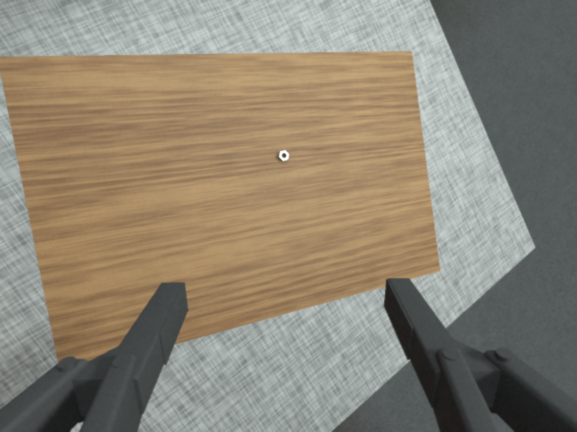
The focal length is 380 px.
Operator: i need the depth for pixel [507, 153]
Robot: 1805 millimetres
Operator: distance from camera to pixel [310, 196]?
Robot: 423 millimetres
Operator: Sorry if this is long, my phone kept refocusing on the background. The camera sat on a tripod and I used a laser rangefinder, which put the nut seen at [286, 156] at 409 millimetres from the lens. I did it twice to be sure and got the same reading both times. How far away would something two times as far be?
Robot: 818 millimetres
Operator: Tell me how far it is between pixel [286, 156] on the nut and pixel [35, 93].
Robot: 237 millimetres
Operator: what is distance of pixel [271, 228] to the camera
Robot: 407 millimetres
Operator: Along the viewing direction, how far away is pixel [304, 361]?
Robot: 422 millimetres
